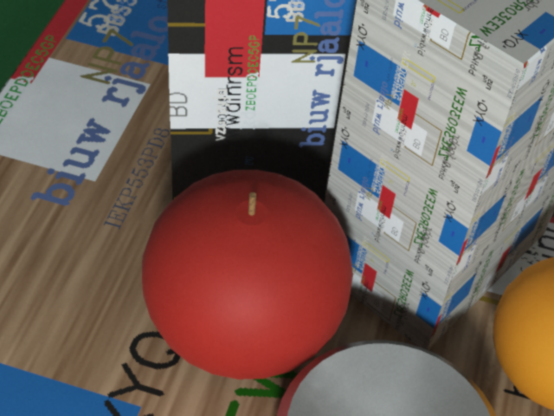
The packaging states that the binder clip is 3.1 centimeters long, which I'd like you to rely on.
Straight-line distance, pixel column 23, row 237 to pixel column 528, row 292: 22.3 centimeters.
